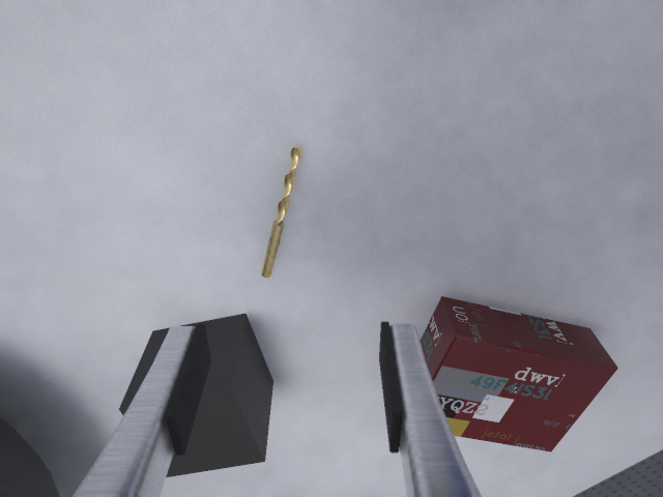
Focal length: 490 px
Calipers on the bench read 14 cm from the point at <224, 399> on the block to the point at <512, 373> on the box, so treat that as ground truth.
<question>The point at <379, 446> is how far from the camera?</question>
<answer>32 cm</answer>
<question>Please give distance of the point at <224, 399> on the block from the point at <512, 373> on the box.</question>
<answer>14 cm</answer>
